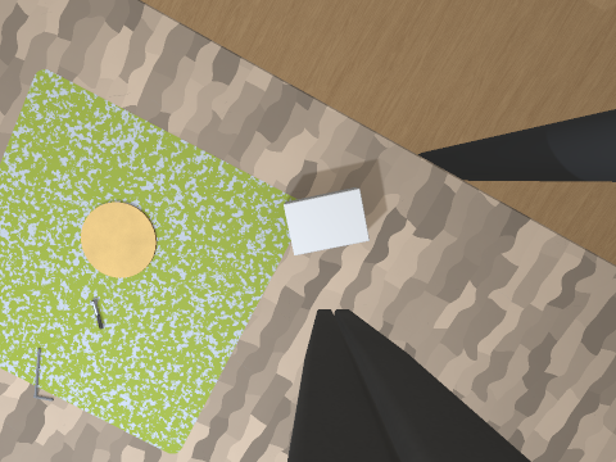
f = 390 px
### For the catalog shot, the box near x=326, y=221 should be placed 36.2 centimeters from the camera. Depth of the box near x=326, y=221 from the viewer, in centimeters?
approx. 40.1 centimeters

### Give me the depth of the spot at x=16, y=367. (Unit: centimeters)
approx. 46.6 centimeters

